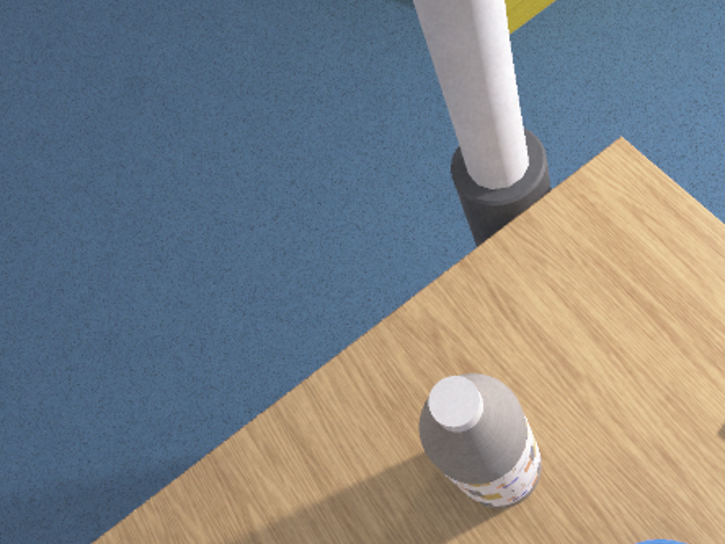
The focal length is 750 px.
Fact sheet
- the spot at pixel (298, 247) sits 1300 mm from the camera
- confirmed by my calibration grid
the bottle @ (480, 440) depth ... 321 mm
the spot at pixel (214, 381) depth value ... 1238 mm
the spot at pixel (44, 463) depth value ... 1267 mm
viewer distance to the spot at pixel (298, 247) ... 1300 mm
